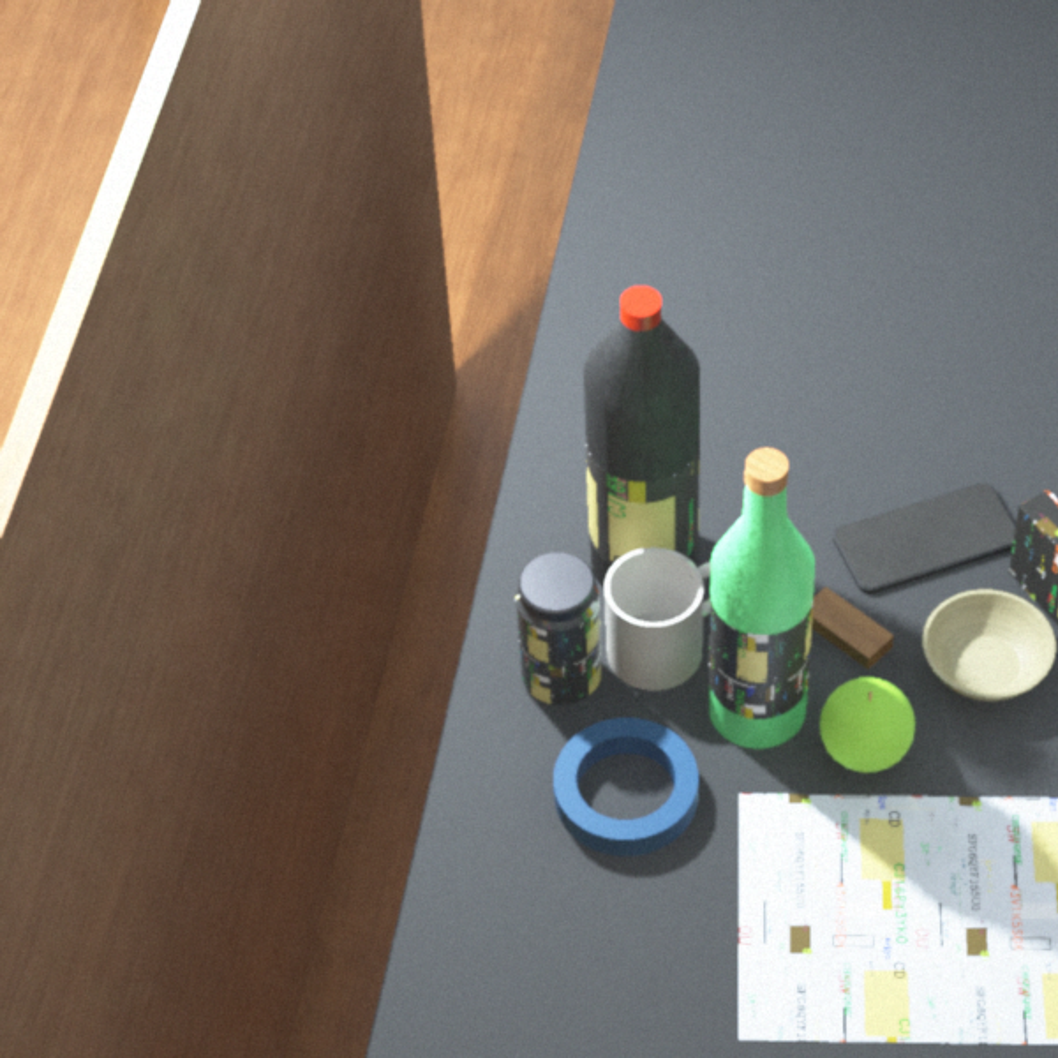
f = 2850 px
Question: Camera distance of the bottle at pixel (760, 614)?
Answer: Roughly 208 cm

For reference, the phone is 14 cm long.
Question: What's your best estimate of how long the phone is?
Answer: 14 cm

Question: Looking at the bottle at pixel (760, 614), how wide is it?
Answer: Roughly 7 cm

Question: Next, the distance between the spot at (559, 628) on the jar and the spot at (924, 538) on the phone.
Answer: Roughly 34 cm

